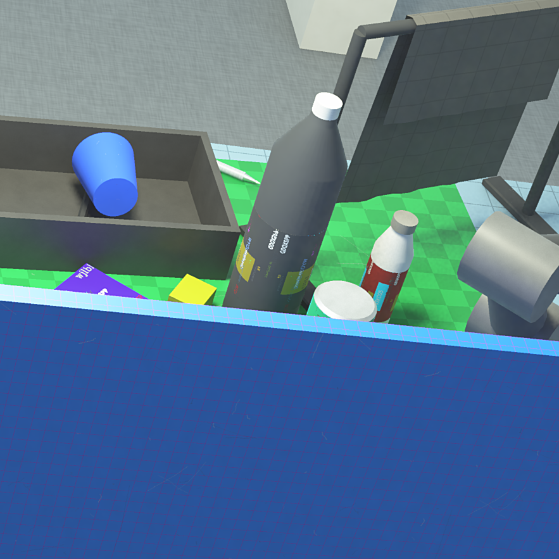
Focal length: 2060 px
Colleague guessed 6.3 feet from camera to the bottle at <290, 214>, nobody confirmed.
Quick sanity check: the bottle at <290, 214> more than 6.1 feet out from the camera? yes
